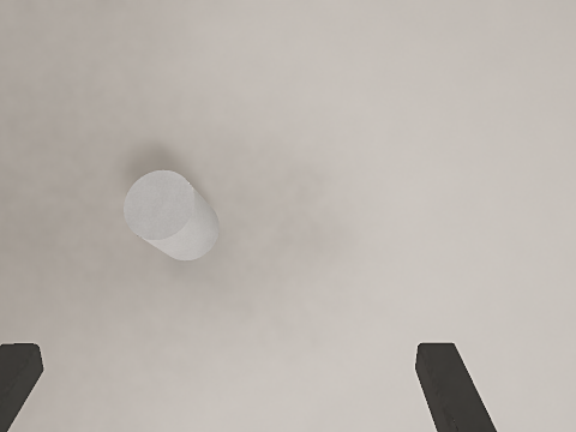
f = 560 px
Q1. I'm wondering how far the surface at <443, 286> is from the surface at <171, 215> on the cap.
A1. approx. 99 millimeters

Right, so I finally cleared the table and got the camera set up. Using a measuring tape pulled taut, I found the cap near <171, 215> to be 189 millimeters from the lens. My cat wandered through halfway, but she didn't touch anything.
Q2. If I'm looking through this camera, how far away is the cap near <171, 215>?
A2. 189 millimeters

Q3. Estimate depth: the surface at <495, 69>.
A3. approx. 221 millimeters

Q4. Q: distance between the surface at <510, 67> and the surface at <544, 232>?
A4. approx. 68 millimeters

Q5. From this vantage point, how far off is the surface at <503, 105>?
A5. approx. 216 millimeters

